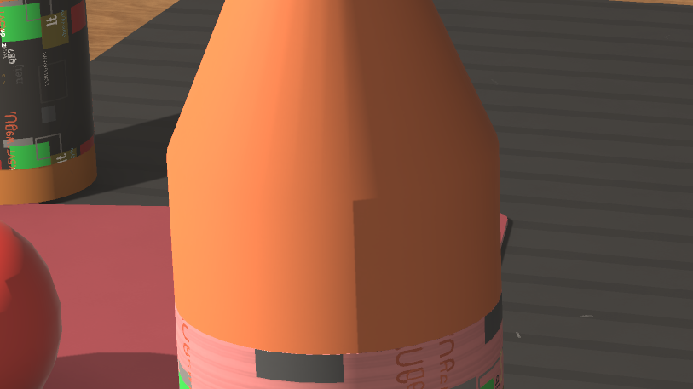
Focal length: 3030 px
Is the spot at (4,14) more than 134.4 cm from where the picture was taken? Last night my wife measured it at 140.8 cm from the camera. Yes.
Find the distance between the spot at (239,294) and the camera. About 78.8 cm.
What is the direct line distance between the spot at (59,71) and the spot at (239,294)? About 65.4 cm.
